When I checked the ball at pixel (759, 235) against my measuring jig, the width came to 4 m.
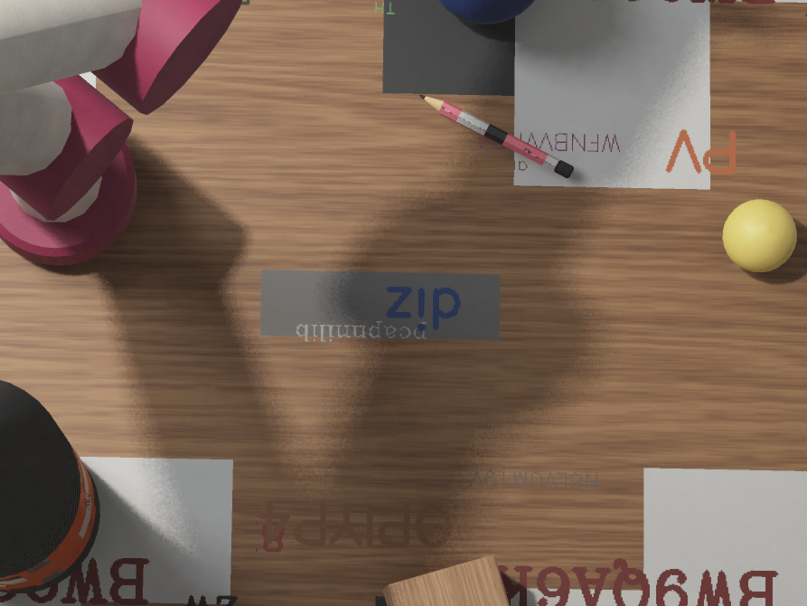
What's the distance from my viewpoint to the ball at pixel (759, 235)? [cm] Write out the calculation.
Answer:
4 m can't be right, so I'll go by the picture.
Real size: about 3.9 cm
Edge pixels: (723, 235), (796, 235)
Size in pixels = 796 - 723 = 73 px
Focal length: about 2480 px
Distance from the camera = focal length * real size / size in pixels = 2480 * 3.9 / 73 = 132.5 cm
